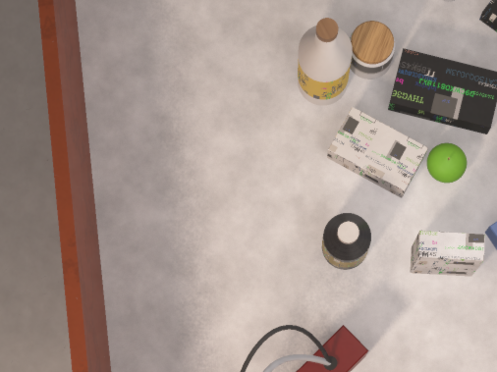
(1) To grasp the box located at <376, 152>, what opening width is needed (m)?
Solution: 0.08
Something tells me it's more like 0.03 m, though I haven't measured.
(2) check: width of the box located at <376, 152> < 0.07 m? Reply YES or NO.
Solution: NO
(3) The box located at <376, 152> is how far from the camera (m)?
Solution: 2.53
